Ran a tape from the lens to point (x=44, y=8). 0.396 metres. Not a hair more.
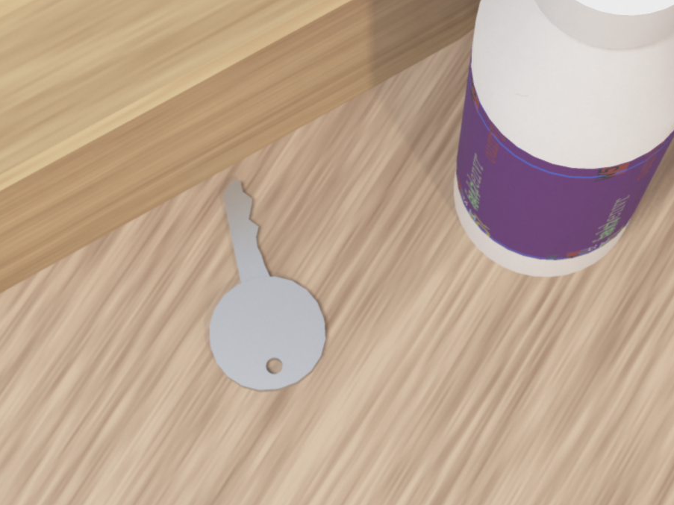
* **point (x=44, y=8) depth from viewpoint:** 0.396 metres
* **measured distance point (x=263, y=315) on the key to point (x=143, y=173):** 0.046 metres
